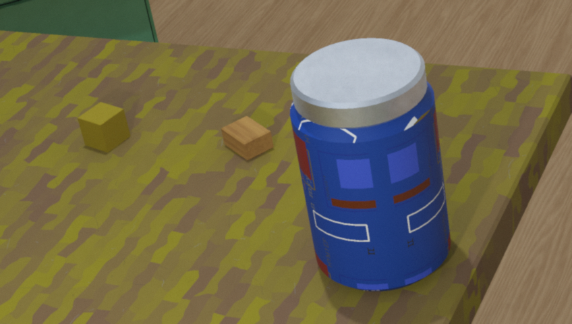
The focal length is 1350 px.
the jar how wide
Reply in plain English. roughly 2.9 inches
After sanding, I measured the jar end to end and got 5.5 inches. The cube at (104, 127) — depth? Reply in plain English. Depth: 36.2 inches.
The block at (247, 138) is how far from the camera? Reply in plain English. Depth: 35 inches.
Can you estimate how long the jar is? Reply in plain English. 5.5 inches end to end.
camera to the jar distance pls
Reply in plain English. The camera is 27.7 inches from the jar.
